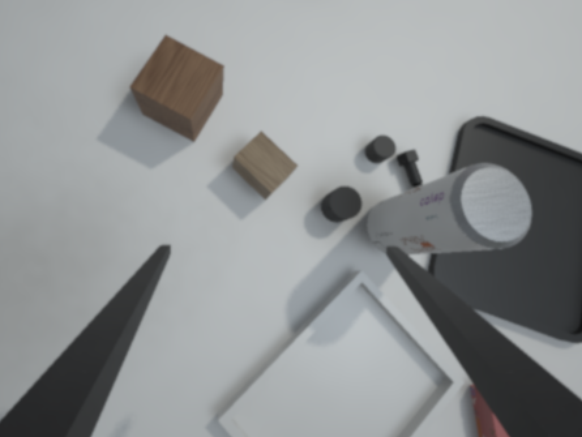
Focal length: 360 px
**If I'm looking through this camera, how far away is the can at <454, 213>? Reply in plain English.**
Its depth is about 22.9 centimetres.

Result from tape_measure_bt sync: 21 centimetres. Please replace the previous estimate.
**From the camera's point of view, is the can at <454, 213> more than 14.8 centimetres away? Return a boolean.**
True

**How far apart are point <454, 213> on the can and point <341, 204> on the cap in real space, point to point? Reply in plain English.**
I get 10.1 centimetres.

